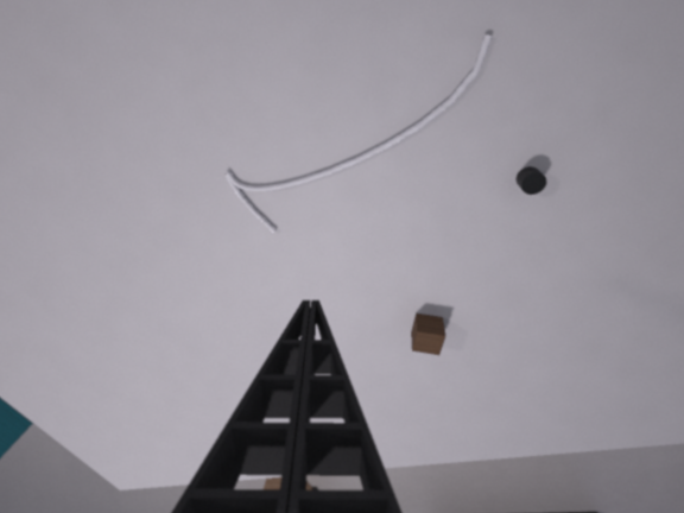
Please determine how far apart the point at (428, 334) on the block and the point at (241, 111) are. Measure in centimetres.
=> 35 centimetres
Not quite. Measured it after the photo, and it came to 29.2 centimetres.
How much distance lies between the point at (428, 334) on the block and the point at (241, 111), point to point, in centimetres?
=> 29.2 centimetres
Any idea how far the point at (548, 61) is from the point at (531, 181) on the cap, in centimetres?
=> 8.9 centimetres
